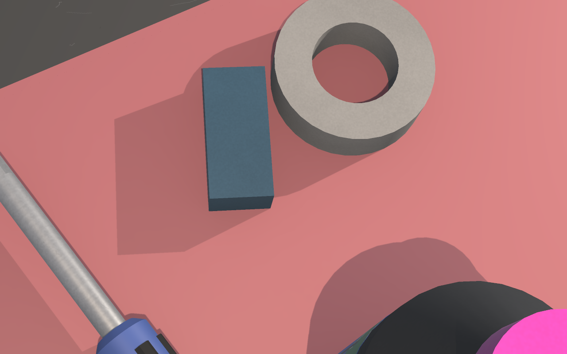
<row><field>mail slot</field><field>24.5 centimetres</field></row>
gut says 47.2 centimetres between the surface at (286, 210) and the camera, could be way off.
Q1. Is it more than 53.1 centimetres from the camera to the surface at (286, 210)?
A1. no

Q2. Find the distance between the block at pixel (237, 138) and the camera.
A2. About 33.7 centimetres.

